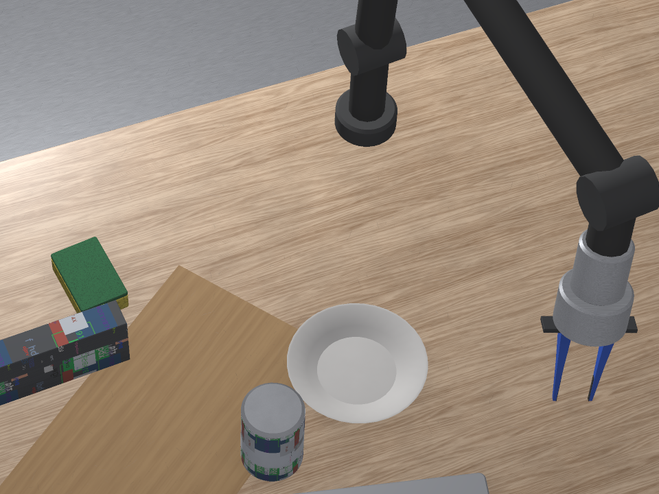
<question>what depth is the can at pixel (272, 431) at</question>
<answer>Seen from the camera, the can at pixel (272, 431) lies at a depth of 2.35 meters.</answer>
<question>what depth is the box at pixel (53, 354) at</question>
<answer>The range from the camera to the box at pixel (53, 354) is 2.45 meters.</answer>
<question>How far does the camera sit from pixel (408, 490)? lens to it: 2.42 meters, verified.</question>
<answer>In camera coordinates, pixel (408, 490) has a depth of 2.42 meters.</answer>
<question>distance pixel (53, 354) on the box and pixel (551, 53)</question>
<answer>The Euclidean distance from pixel (53, 354) on the box to pixel (551, 53) measures 0.69 meters.</answer>
